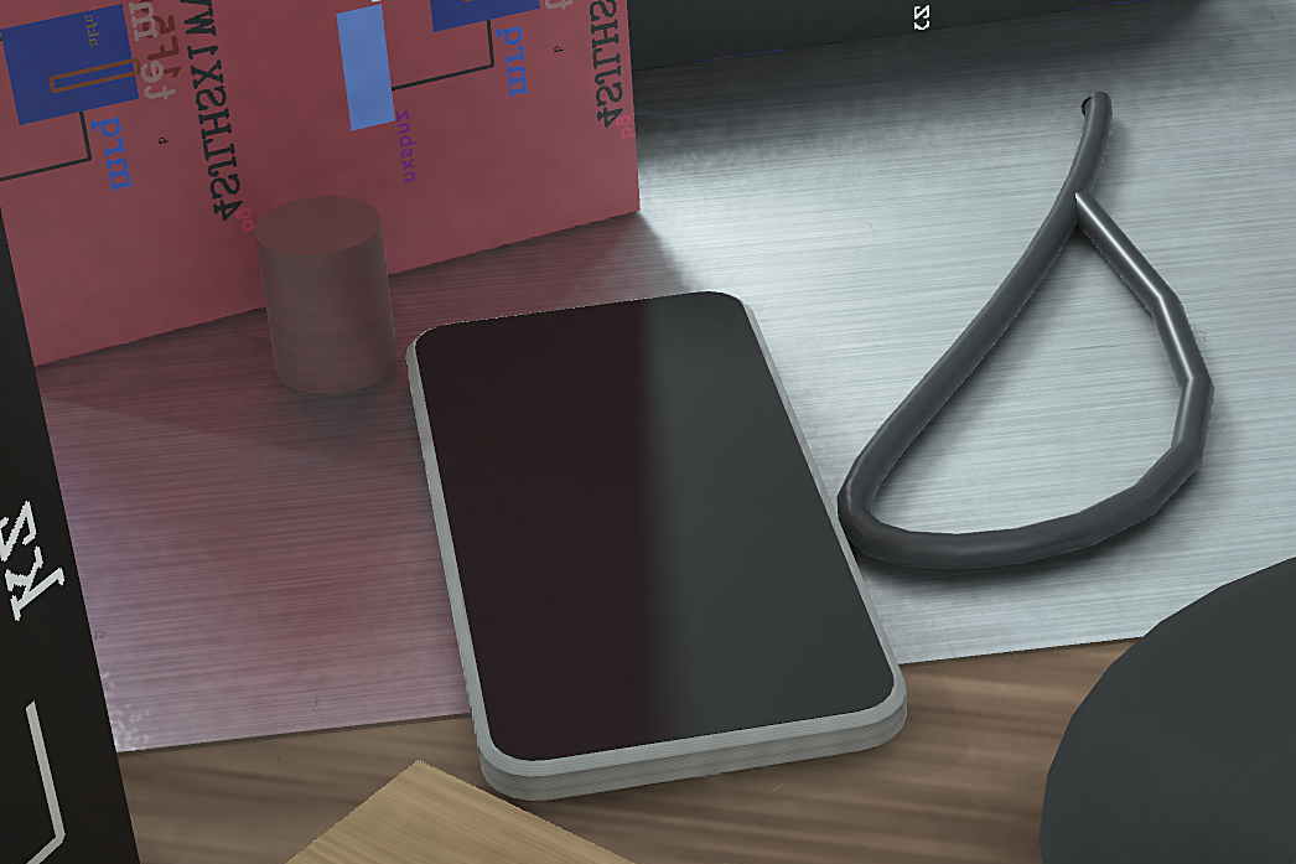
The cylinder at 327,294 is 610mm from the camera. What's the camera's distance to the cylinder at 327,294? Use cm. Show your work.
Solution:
Distance from the camera: about 61.0 cm (as stated)
So the depth is 61.0 cm.
